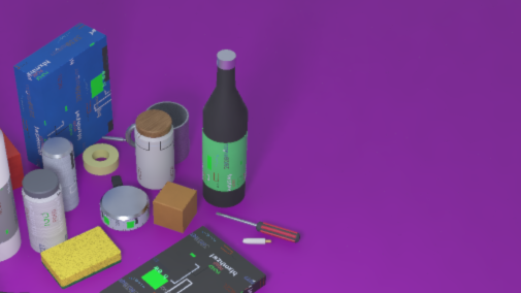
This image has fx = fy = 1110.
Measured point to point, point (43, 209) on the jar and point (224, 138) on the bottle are 0.32 meters apart.
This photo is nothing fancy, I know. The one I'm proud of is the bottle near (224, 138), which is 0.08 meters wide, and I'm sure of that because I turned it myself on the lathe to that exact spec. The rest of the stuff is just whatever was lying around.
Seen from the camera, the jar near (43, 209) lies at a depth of 1.94 meters.
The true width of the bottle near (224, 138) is 0.08 meters.
